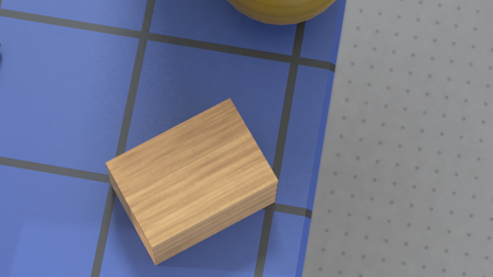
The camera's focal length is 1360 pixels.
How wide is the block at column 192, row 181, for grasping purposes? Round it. 4cm
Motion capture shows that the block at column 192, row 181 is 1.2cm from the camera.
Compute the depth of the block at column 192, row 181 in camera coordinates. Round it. 1.2cm can't be right. It looks like about 38cm.
